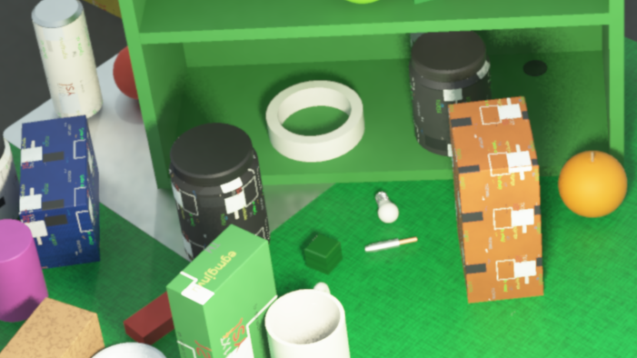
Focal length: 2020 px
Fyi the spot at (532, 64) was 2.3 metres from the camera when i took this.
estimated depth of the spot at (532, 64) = 2.3 metres
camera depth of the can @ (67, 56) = 2.26 metres
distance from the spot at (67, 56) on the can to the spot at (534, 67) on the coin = 0.53 metres
